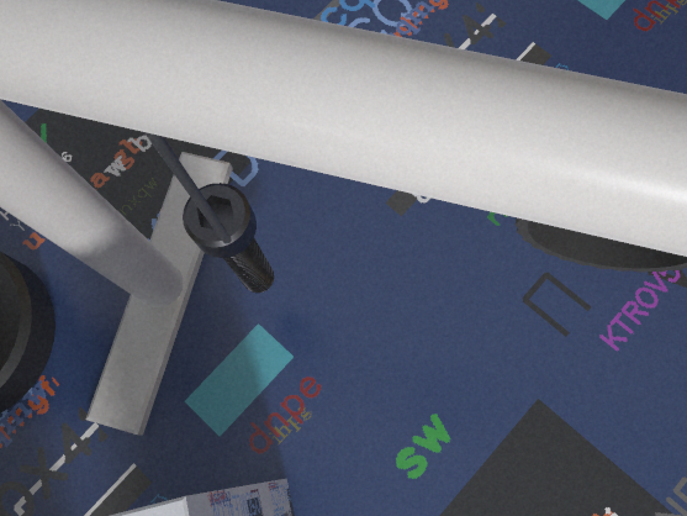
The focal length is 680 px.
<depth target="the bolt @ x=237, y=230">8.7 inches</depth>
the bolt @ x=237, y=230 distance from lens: 8.7 inches
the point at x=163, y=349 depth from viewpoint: 13.2 inches
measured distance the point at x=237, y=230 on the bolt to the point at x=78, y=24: 4.6 inches
